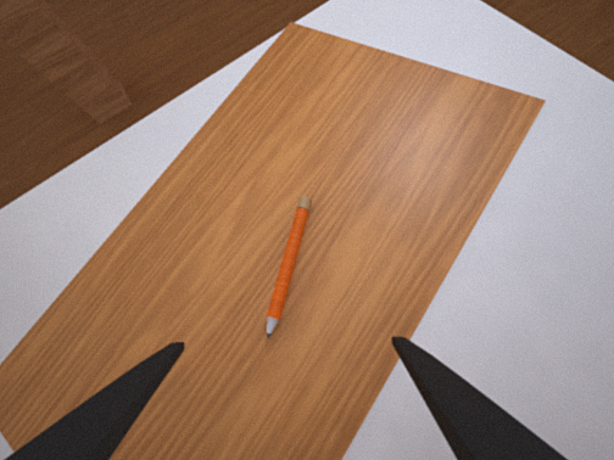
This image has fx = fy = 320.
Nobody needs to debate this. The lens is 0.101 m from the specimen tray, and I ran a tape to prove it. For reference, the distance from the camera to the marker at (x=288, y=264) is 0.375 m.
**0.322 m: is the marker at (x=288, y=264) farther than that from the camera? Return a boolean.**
True

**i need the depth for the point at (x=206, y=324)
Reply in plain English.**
The depth of the point at (x=206, y=324) is 0.384 m.

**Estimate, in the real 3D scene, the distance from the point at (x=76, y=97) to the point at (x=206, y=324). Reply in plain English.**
As the crow flies, the point at (x=76, y=97) to the point at (x=206, y=324) is 2.316 m.

